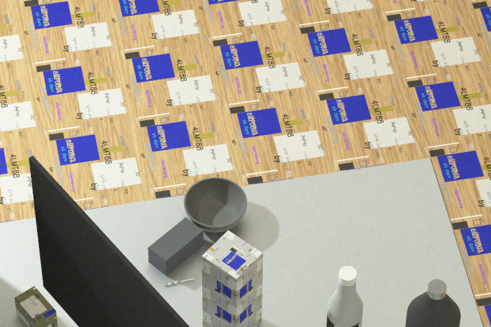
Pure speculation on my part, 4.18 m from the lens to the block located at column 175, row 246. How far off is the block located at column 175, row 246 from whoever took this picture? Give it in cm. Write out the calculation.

Physical size: about 10.6 cm
Opposite edges: (152, 265), (198, 227)
Apparent size = sqrt((198 - 152)^2 + (265 - 227)^2) = 60 px
Focal length: about 2250 px
Depth = focal length * physical size / apparent size = 2250 * 10.6 / 60 = 397.5 cm
